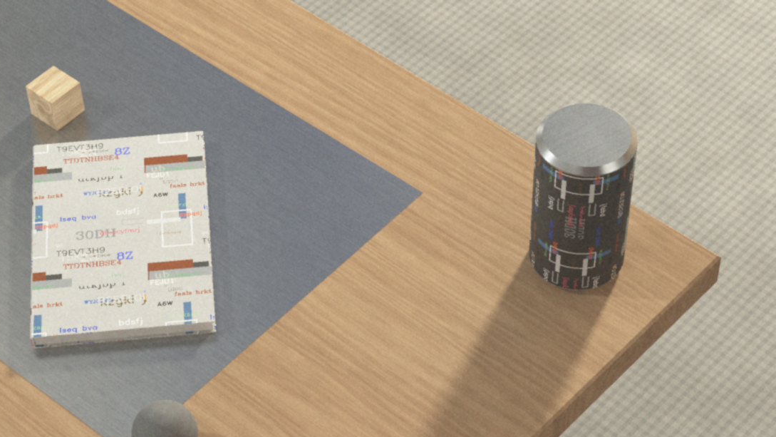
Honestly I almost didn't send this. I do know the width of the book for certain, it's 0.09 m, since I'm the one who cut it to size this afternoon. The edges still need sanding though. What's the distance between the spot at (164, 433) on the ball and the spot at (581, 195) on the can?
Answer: 0.22 m
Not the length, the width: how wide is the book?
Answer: 0.09 m
